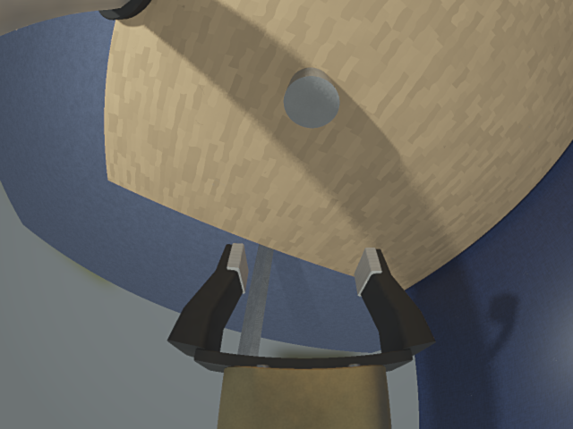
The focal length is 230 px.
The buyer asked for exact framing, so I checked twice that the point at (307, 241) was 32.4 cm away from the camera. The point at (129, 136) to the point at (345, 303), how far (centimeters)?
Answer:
I get 230.2 cm.
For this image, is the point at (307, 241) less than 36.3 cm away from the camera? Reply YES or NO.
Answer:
YES
